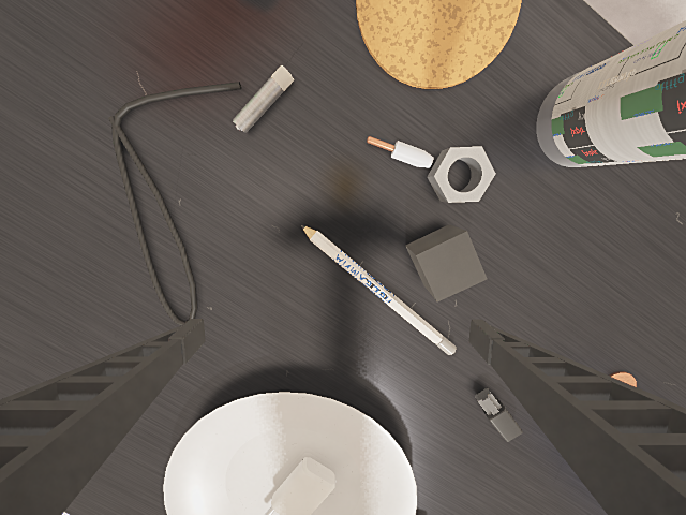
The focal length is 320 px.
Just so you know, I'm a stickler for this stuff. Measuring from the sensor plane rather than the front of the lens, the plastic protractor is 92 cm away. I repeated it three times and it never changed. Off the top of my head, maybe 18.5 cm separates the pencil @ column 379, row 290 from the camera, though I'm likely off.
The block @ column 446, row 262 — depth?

Approximately 18.6 cm.

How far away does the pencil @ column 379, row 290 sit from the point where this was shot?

Approximately 21.6 cm.

